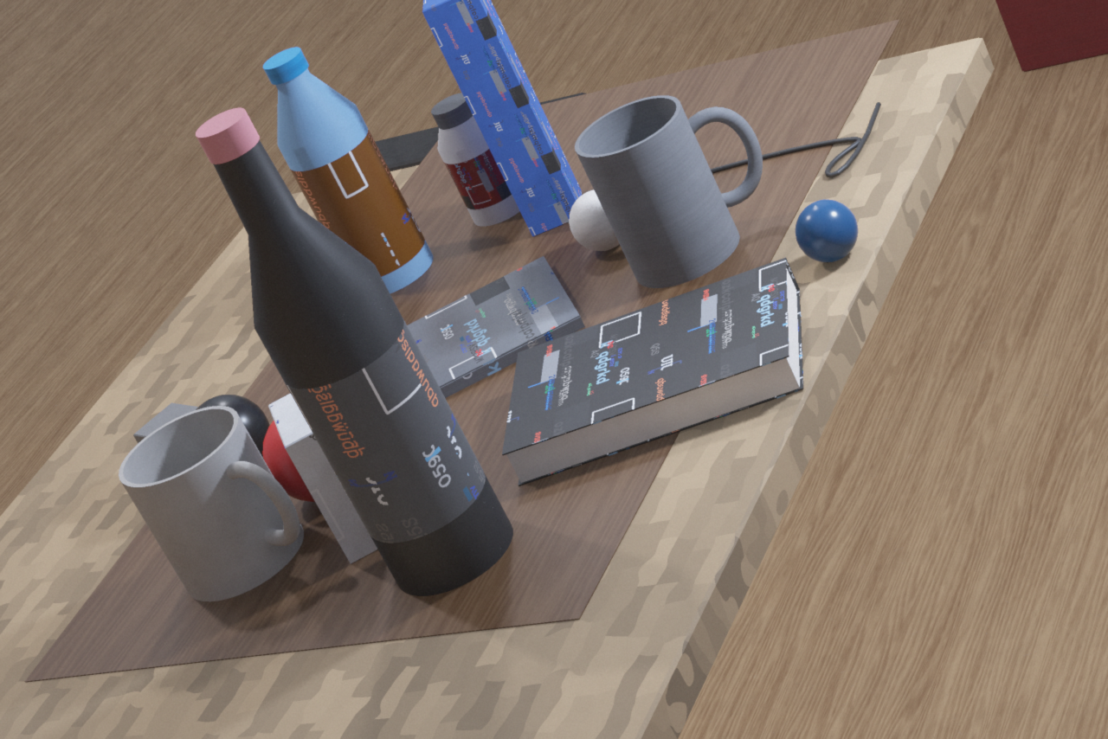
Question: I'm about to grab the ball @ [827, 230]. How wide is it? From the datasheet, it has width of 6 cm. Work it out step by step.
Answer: Actual size ≈ 6.0 cm (your figure)
No estimate is needed, so the answer is 6.0 cm.
